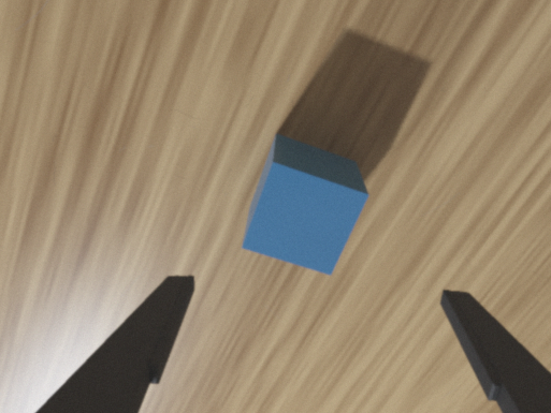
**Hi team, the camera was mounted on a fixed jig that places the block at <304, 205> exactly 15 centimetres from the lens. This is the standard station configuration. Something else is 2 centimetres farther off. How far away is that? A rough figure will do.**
17 centimetres

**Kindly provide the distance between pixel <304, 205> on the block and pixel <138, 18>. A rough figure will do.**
~9 centimetres

